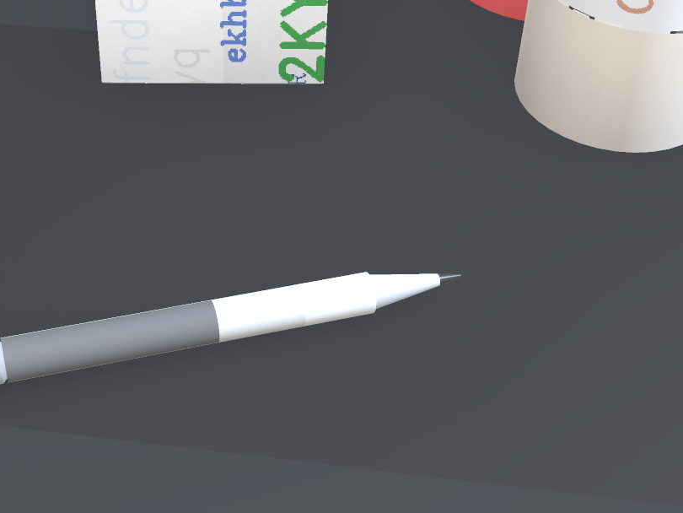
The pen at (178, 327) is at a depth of 0.29 meters.
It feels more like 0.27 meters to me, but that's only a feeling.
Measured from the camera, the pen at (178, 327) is 0.29 meters away.
